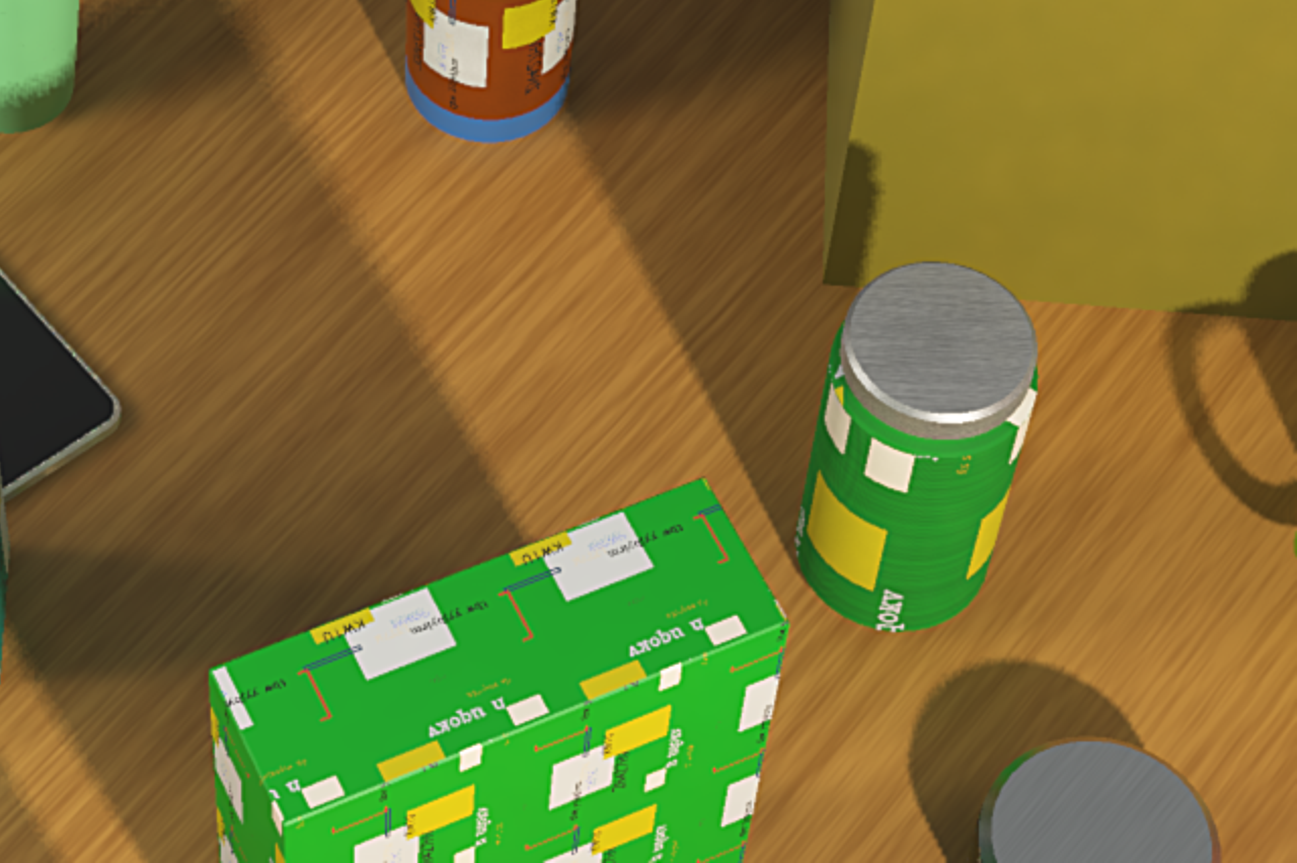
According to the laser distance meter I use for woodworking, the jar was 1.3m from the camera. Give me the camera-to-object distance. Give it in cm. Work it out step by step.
Distance = 130.0 cm, as given
Answer: 130.0 cm
